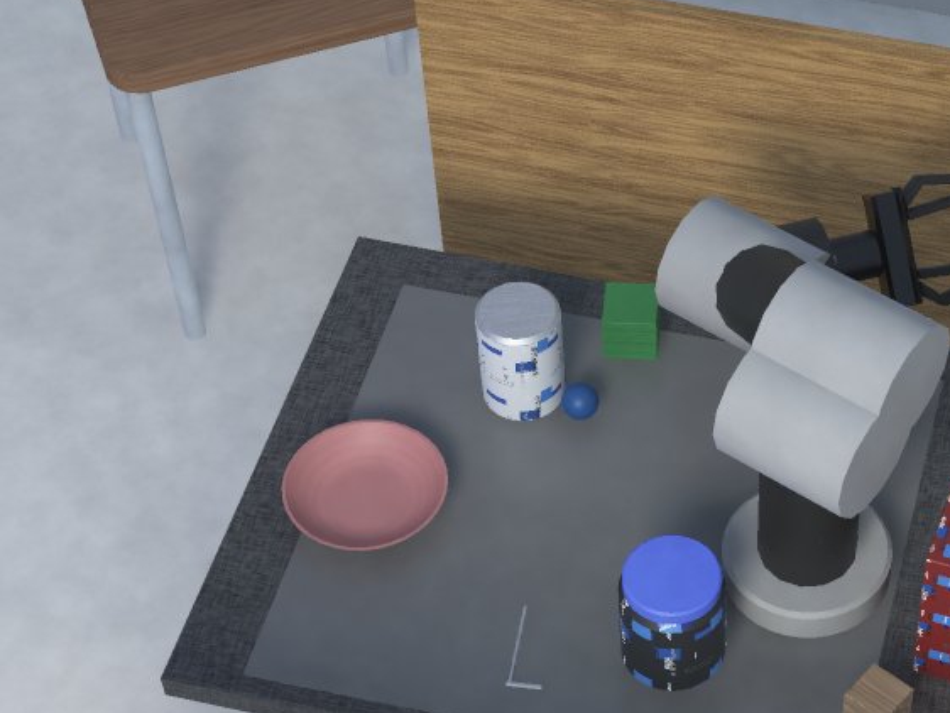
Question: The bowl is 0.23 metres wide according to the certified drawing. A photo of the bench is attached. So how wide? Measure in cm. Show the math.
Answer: Real span = 23.0 cm (given)
No estimate is needed, so the answer is 23.0 cm.
